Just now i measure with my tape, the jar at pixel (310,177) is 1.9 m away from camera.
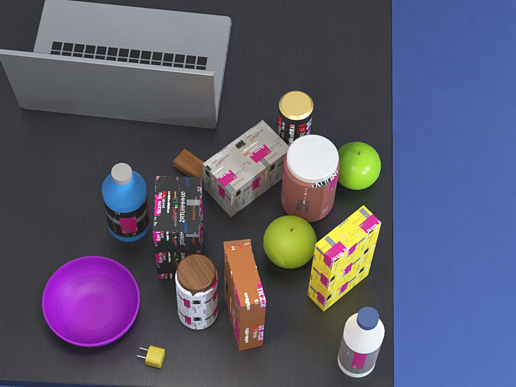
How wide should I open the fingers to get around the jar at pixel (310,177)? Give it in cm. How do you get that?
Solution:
Distance from the camera = 190.0 cm, as given
Edges: (283, 173), (336, 182)
Apparent size = √((336 - 283)² + (182 - 173)²) = 54 px
Focal length ≈ 1250 px
Actual size = distance from the camera · apparent size / focal length = 190.0 · 54 / 1250 = 8.2 cm
